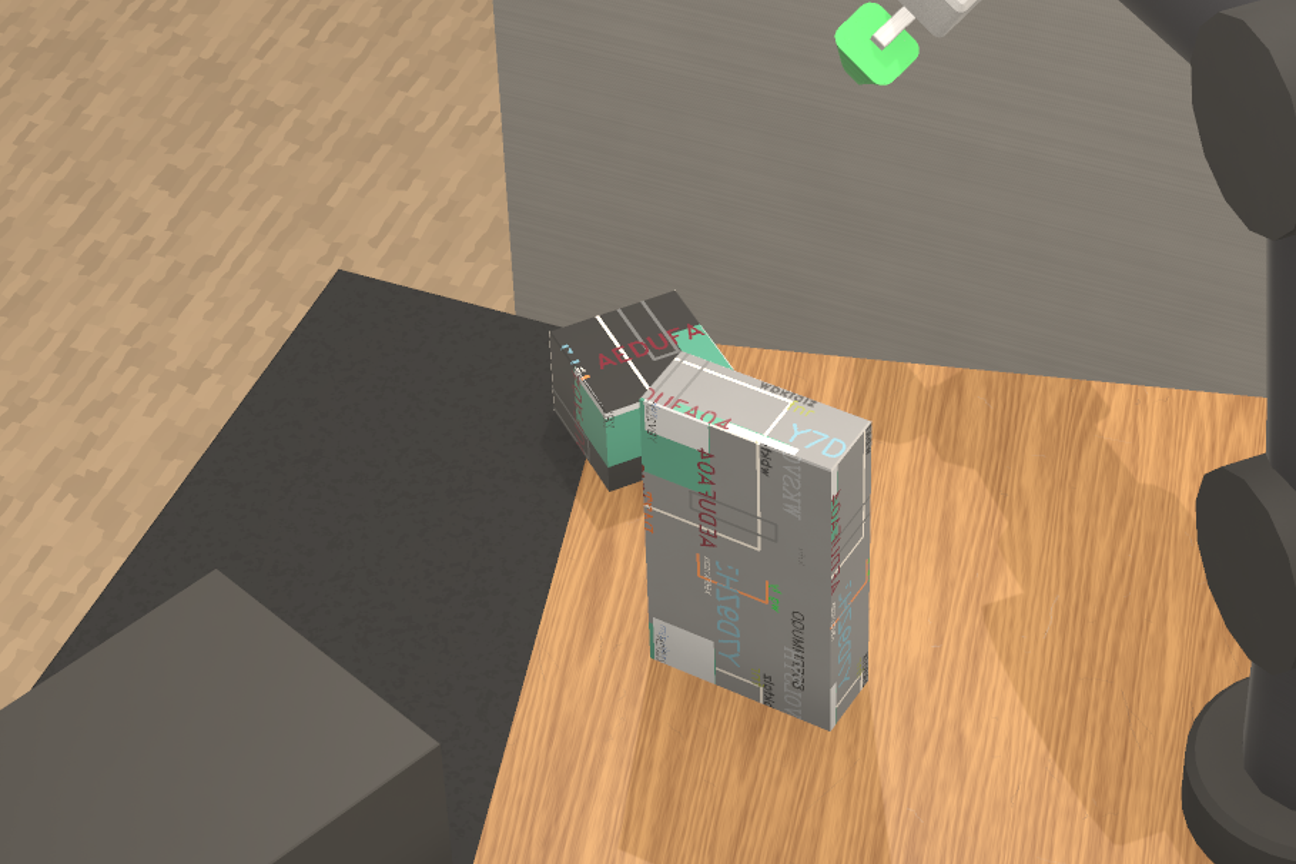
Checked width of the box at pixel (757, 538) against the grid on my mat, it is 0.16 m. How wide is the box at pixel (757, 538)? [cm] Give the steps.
True span ≈ 16.0 cm, as given
So the width is 16.0 cm.
